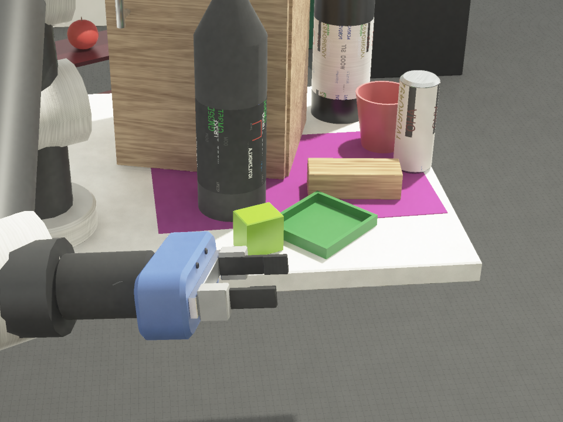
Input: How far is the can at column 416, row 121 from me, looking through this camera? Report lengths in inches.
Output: 53.6
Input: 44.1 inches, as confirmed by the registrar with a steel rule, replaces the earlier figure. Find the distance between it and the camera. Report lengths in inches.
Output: 44.1
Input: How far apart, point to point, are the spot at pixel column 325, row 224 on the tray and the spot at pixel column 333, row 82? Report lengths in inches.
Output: 10.1
